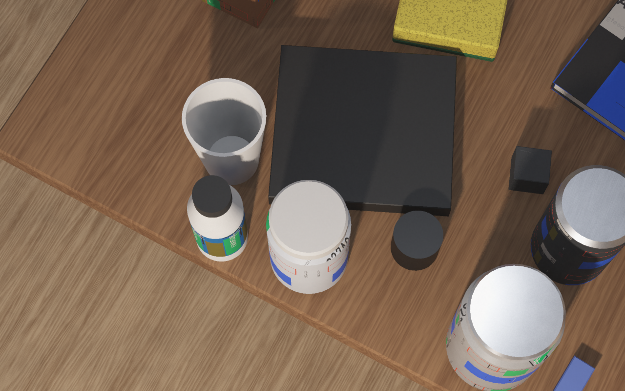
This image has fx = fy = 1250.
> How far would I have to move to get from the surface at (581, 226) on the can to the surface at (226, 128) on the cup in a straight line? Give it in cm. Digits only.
31.6
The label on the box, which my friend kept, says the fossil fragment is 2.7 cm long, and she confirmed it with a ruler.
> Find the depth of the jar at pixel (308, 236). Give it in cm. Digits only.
93.5
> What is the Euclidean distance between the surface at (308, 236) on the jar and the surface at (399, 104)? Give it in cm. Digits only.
19
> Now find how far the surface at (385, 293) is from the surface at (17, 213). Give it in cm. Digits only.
85.6
